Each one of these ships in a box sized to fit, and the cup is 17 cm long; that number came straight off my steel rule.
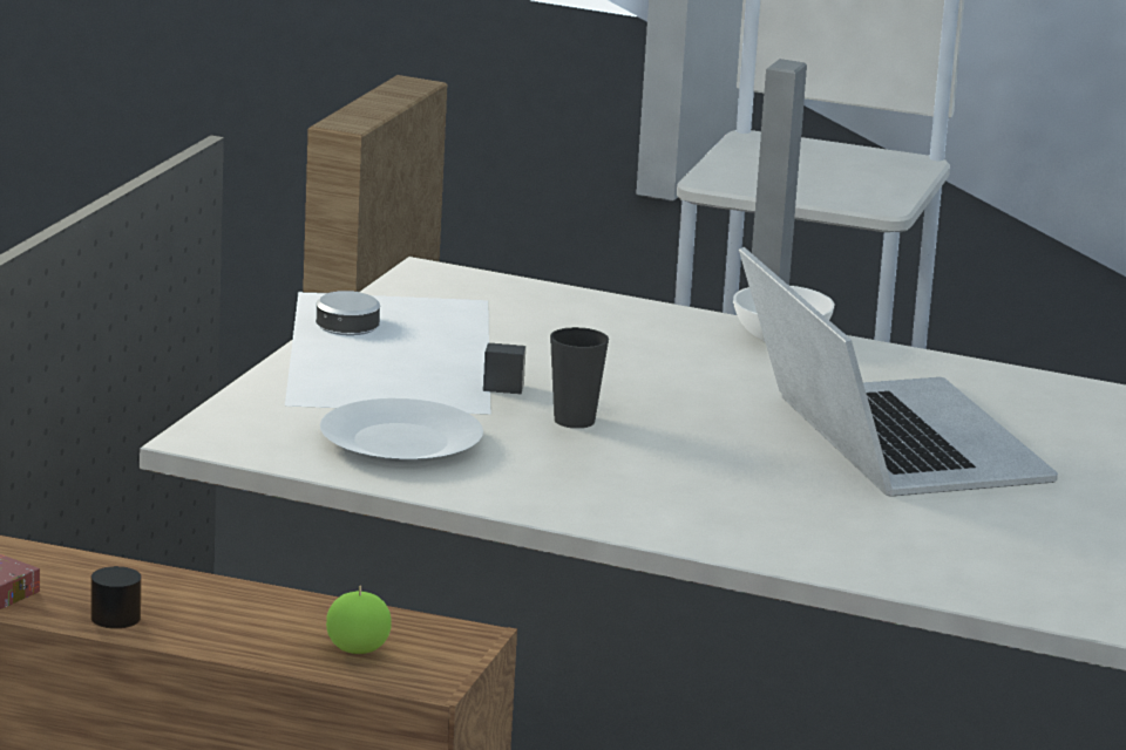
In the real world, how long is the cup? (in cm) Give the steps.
Actual span = 17.0 cm, as given
No estimate is needed, so the answer is 17.0 cm.
